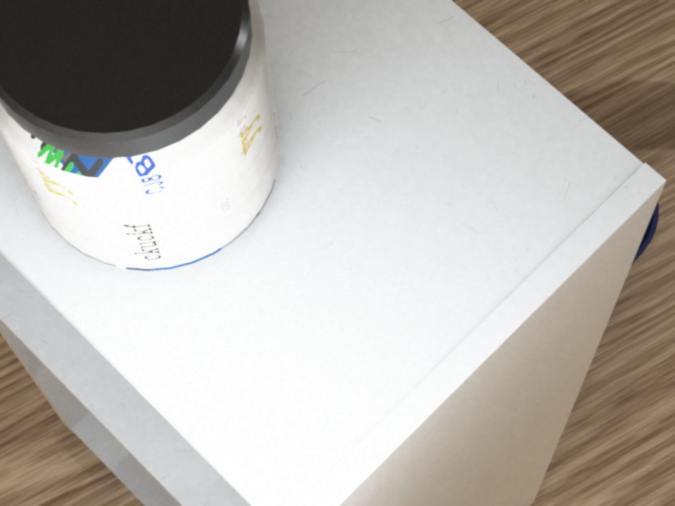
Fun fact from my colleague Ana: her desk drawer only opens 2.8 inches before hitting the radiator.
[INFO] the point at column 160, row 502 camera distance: 41.4 inches
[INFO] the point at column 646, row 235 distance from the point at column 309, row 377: 19.8 inches
